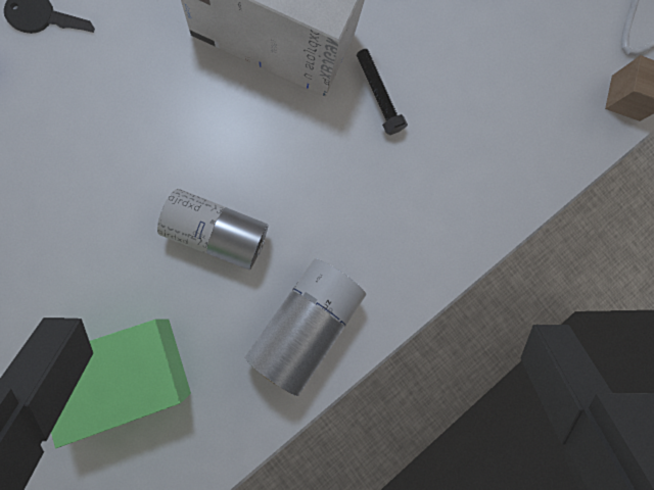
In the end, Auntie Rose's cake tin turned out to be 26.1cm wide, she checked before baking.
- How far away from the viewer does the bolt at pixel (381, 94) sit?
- about 26.8cm
